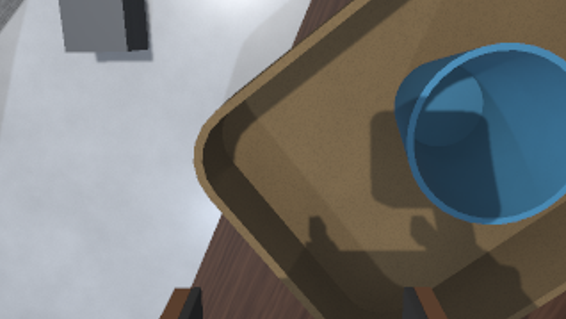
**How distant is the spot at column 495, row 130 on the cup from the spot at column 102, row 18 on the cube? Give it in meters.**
0.23 m

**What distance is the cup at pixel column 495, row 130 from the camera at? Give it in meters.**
0.247 m

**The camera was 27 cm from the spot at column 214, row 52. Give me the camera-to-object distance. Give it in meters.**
0.27 m

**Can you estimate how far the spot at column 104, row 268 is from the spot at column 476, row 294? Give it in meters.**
0.254 m

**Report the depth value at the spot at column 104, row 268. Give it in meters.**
0.318 m

